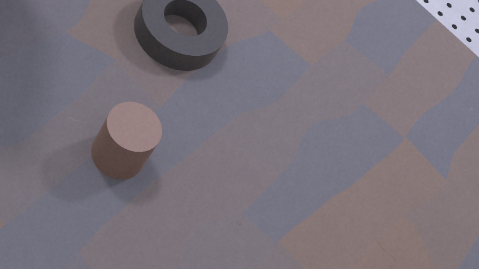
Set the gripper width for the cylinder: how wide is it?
34 millimetres.
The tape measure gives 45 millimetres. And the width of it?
45 millimetres.
